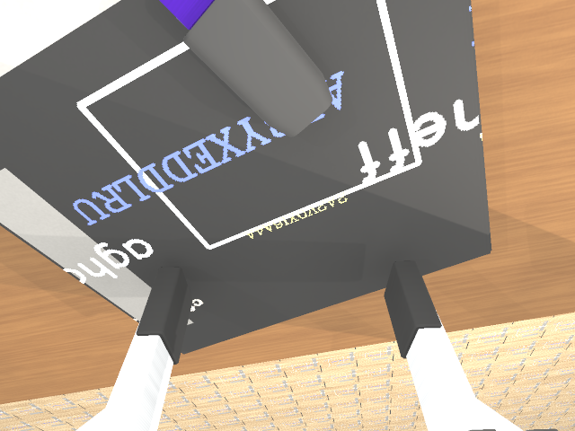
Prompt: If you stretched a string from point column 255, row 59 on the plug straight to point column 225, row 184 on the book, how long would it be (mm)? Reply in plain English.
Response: I get 40 mm.

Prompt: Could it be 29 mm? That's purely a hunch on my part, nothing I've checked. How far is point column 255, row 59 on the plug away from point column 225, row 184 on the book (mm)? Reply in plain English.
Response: About 40 mm apart.

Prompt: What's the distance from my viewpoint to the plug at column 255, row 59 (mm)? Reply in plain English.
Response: Roughly 72 mm.

